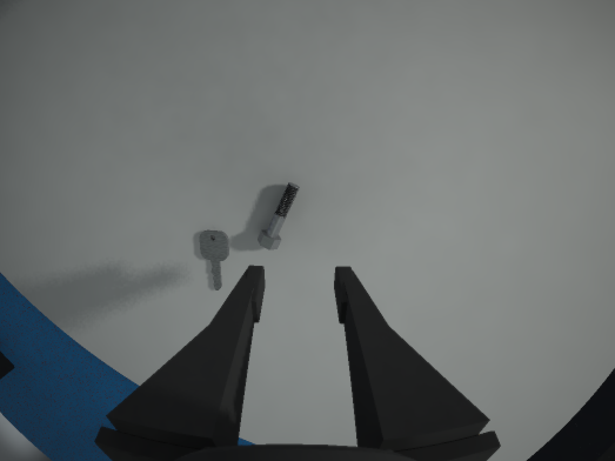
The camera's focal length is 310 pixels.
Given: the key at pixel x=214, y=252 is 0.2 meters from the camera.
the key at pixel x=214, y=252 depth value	0.2 meters
